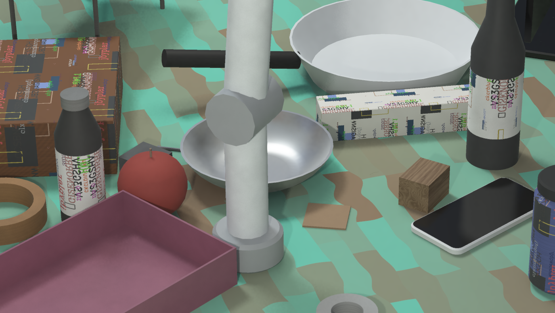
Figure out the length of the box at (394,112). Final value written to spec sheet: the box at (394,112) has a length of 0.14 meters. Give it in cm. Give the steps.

Physical size = 14.0 cm (your figure)
No estimate is needed, so the answer is 14.0 cm.
